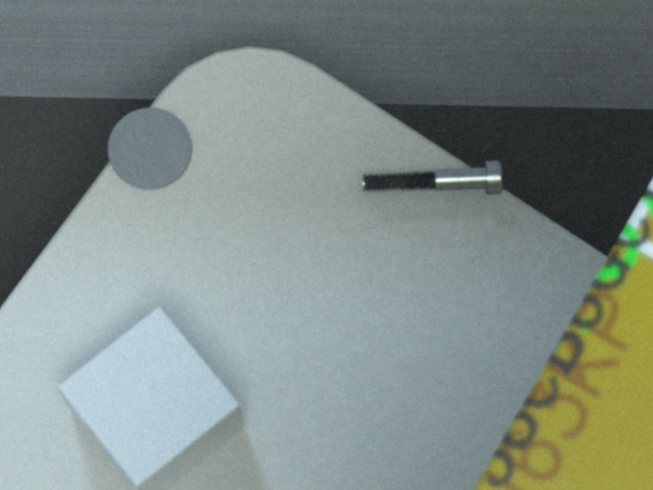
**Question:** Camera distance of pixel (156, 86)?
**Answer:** 0.736 m

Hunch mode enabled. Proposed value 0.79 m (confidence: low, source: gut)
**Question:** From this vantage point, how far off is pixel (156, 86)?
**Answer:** 0.736 m

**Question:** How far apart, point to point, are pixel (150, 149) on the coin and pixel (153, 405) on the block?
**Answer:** 0.084 m

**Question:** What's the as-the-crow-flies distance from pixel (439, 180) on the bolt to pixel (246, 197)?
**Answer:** 0.054 m

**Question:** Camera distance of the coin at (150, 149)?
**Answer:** 0.624 m

